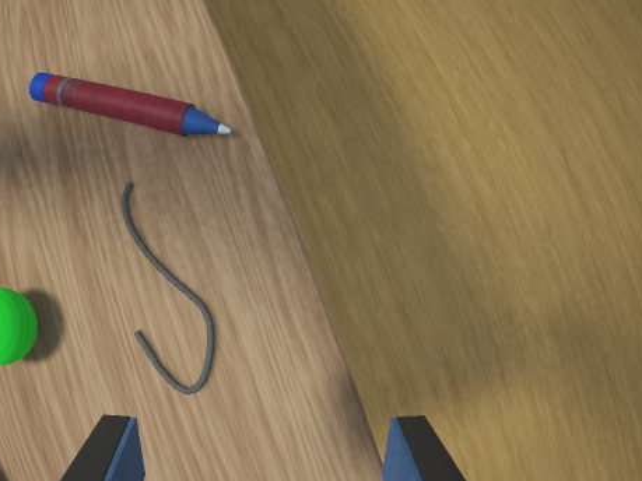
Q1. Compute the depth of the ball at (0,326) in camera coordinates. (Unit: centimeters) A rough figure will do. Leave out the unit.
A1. 19

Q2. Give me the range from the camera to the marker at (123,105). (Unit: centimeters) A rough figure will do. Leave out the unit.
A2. 23

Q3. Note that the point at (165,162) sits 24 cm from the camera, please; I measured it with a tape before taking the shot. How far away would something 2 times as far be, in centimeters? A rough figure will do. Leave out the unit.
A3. 48

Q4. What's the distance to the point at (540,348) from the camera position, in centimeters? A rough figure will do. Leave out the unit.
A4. 93

